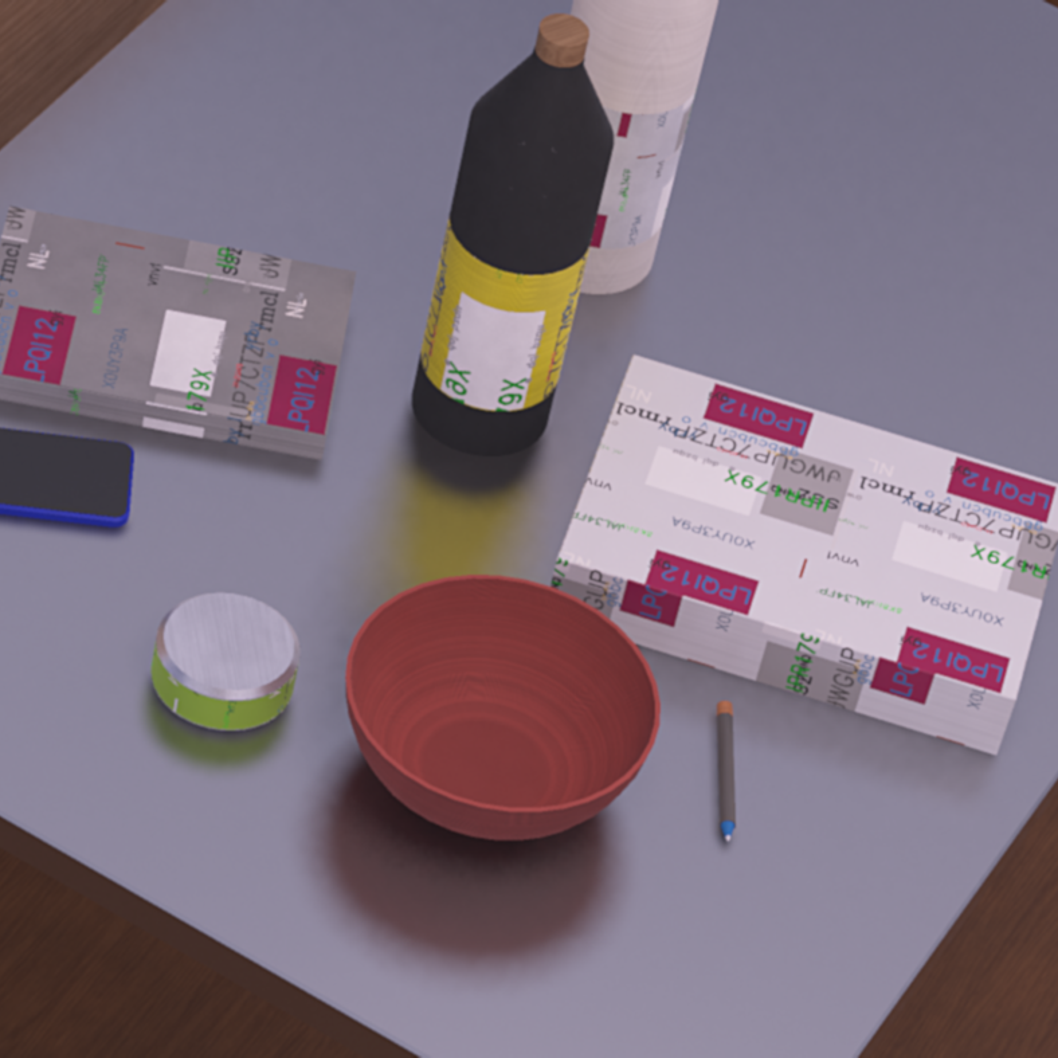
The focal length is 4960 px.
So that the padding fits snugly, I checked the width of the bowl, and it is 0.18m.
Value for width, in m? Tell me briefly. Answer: 0.18m
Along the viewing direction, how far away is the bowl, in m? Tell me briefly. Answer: 2.92m from the camera.
